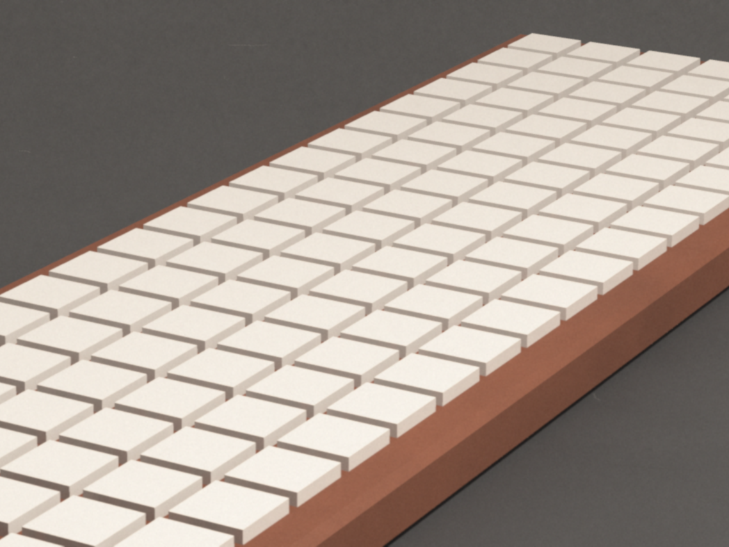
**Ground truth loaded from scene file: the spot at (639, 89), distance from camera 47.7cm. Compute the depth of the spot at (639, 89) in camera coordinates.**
47.7cm

